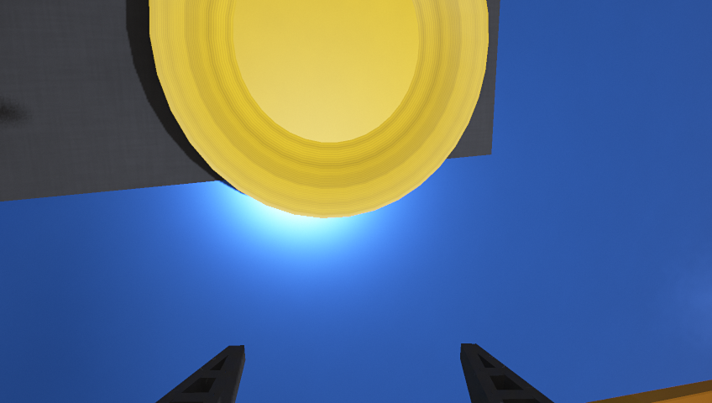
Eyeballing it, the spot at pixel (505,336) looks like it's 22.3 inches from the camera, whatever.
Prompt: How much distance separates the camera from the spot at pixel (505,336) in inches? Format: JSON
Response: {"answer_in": 21.7}

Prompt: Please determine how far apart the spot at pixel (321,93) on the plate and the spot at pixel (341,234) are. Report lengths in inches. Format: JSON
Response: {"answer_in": 4.6}

